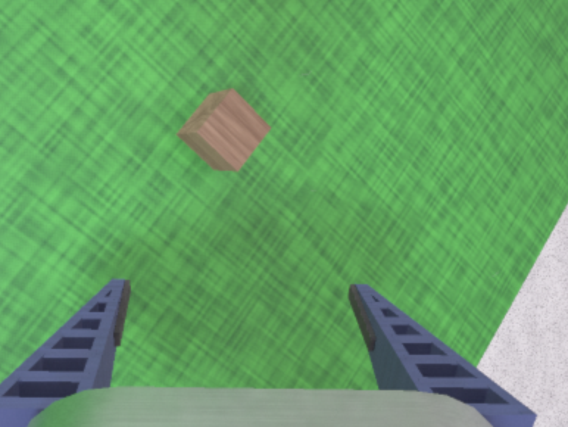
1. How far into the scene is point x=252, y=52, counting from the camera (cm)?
Approximately 25.1 cm.
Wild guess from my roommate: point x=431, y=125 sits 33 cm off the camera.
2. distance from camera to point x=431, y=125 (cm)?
Approximately 31 cm.
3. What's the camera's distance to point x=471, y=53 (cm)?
Approximately 32 cm.
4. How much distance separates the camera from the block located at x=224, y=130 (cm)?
Approximately 22.2 cm.
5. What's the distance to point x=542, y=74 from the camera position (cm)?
Approximately 35.1 cm.
